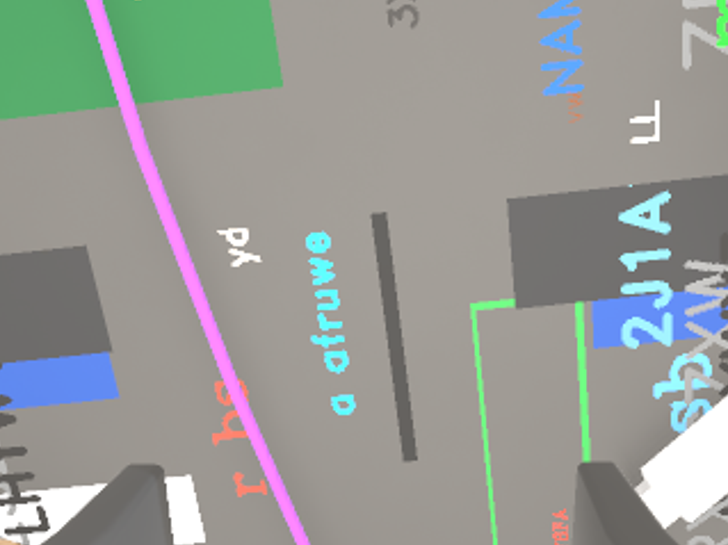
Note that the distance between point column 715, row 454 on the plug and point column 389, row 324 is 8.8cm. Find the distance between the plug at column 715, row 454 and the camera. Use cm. The depth is 14.4cm.
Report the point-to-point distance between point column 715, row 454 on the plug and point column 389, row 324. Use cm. According to the information above, 8.8cm.
